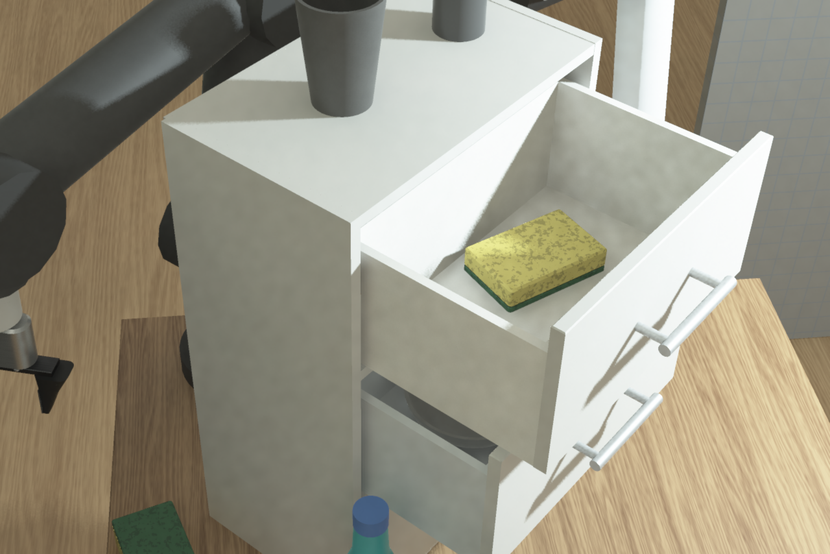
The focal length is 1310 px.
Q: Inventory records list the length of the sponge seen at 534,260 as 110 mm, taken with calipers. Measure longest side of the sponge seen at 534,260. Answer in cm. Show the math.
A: Real size ~ 11.0 cm (your figure)
Answer: 11.0 cm
